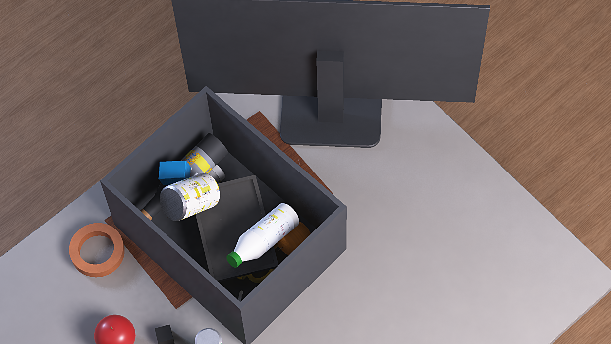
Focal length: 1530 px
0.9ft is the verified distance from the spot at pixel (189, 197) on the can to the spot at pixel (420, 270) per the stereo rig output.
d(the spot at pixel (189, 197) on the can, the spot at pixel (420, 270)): 0.9ft
